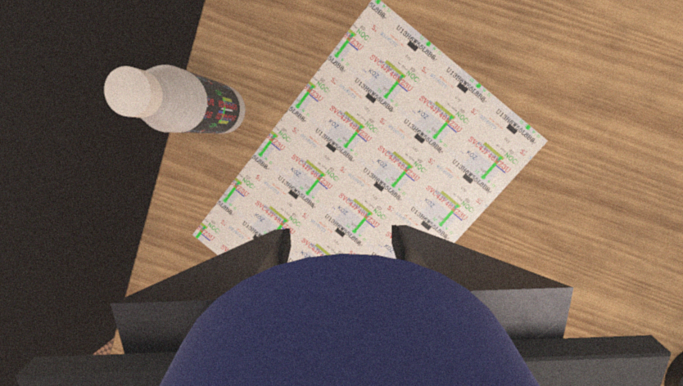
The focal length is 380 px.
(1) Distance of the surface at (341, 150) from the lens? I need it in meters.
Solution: 0.376
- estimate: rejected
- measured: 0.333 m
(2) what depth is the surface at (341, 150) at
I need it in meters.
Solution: 0.333
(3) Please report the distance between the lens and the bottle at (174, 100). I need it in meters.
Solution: 0.23
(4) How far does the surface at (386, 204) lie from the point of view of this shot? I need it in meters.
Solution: 0.337
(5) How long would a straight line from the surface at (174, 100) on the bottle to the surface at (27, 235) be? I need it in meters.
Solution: 0.534
